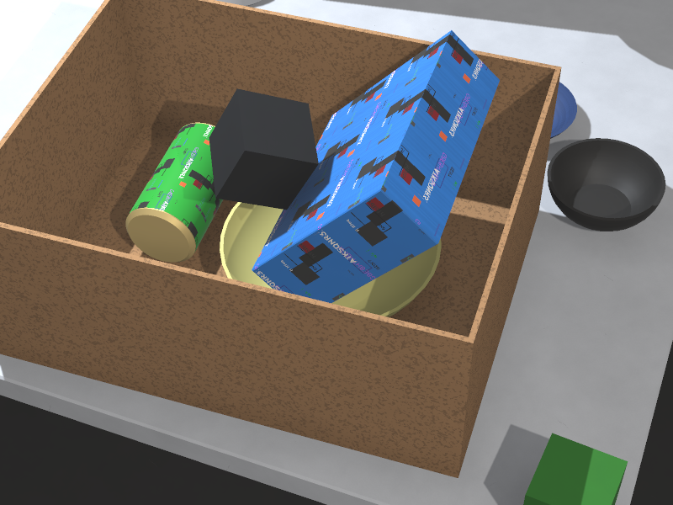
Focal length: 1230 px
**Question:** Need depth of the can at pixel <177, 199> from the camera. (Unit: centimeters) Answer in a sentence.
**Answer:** Measured from the camera, the can at pixel <177, 199> is 106 centimeters away.

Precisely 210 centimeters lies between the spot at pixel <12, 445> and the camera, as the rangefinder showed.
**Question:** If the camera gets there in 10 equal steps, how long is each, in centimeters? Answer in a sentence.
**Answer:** That comes to 21 centimeters.

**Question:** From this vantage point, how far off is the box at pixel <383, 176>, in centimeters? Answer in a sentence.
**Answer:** The box at pixel <383, 176> sits 88.6 centimeters from the camera.

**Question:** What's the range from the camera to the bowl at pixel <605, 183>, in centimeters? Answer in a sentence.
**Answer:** The distance between the lens and the bowl at pixel <605, 183> is 117.3 centimeters.

